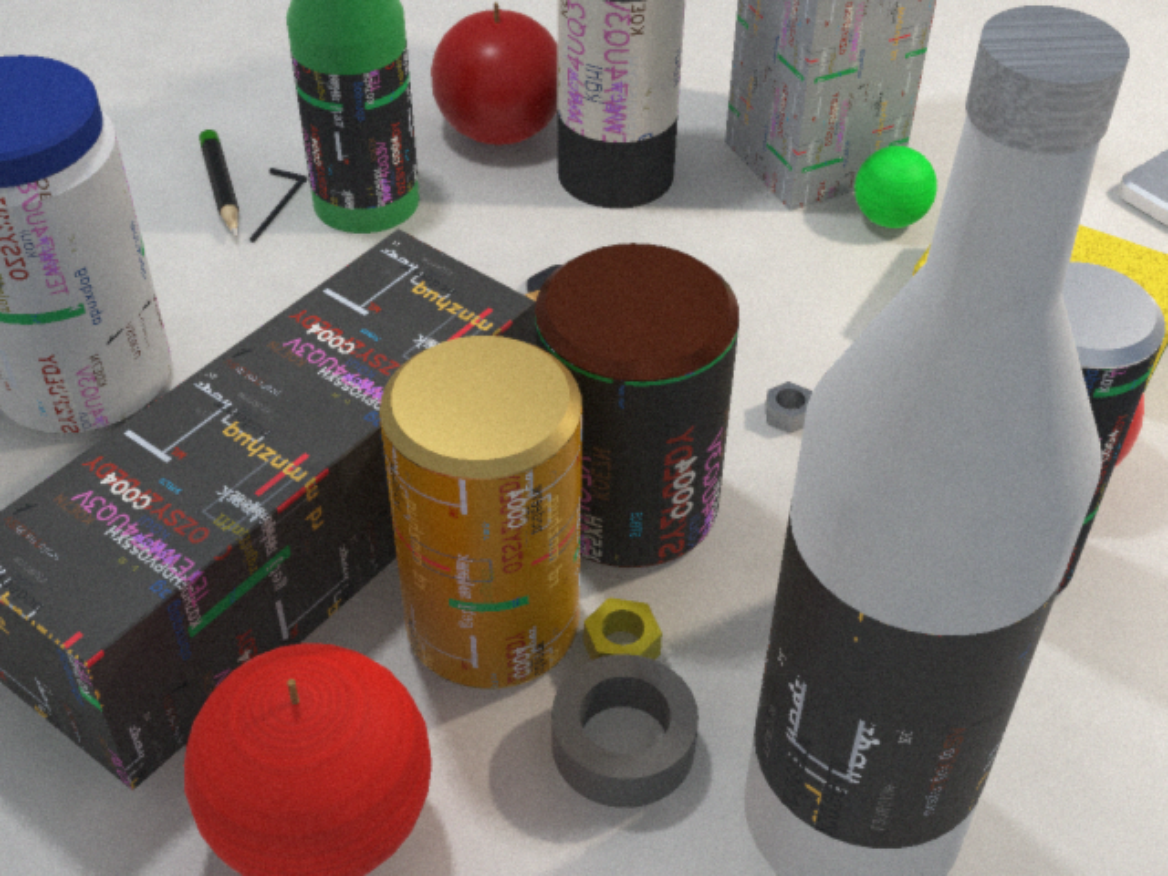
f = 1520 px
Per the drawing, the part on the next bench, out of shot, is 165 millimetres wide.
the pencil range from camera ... 762 millimetres.
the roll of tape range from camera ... 516 millimetres.
